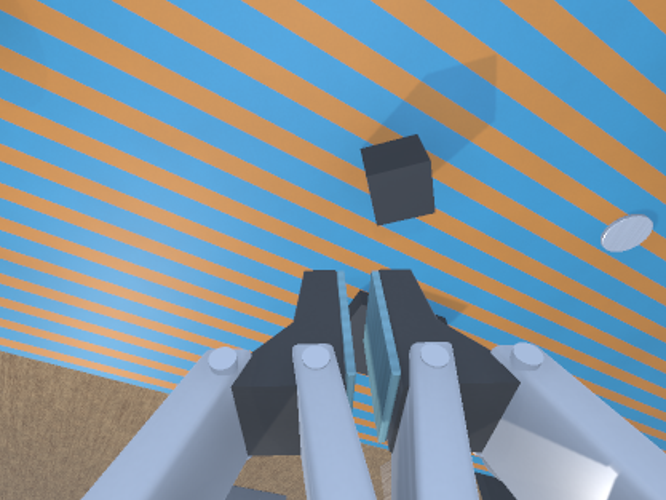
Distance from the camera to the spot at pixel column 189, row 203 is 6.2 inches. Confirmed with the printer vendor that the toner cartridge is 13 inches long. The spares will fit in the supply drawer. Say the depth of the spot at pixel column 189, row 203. 6.2 inches
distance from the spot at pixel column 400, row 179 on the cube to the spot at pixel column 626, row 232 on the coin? 4.5 inches
